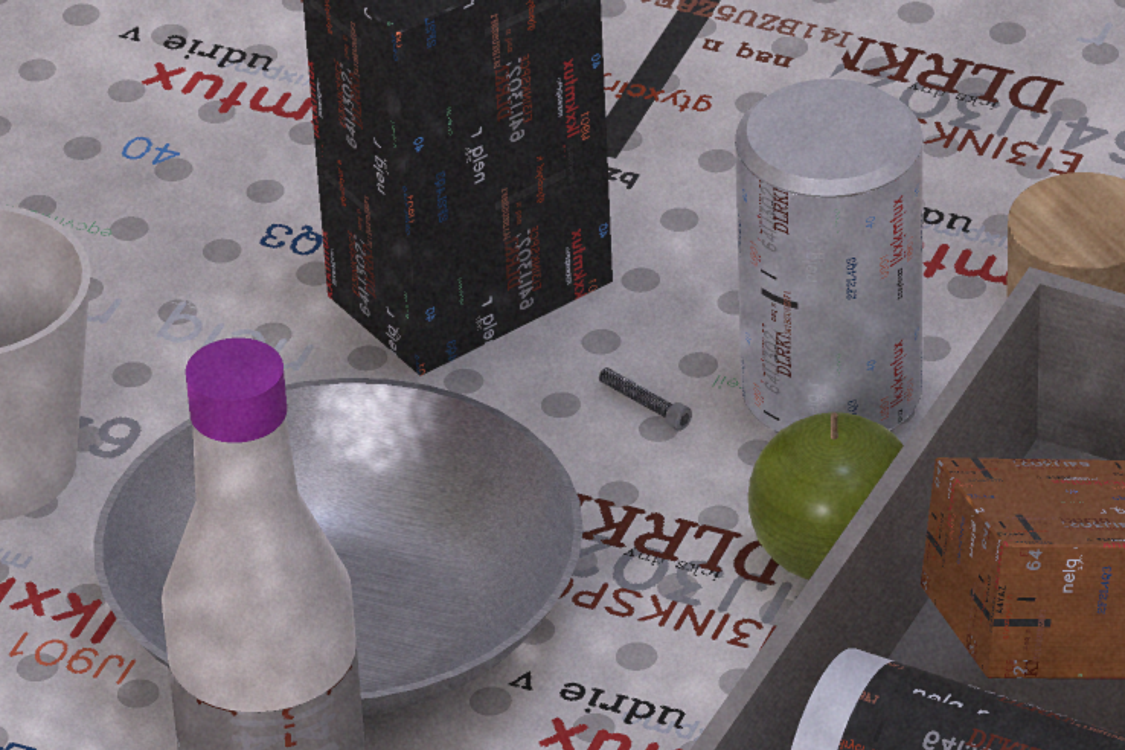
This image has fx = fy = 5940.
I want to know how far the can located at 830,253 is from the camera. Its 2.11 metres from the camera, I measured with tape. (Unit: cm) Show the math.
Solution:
Distance from the camera ≈ 211.0 cm (from the question)
Answer: 211.0 cm
